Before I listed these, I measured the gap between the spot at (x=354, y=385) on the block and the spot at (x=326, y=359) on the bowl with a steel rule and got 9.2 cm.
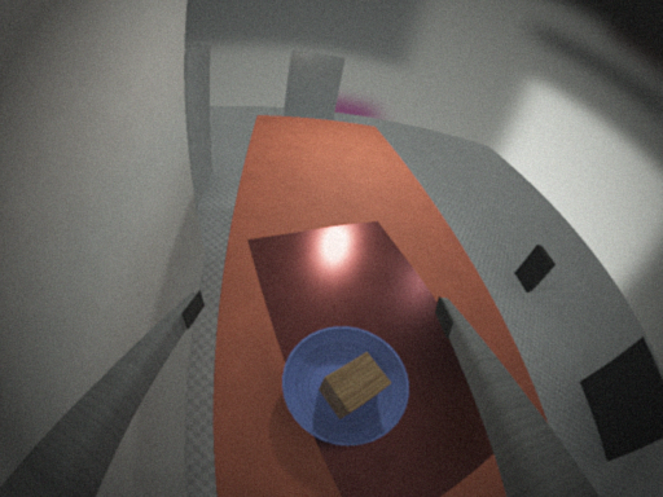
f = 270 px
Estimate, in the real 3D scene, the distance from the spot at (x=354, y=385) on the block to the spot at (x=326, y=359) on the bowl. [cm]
9.2 cm
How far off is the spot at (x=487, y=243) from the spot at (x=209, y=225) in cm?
266.6 cm
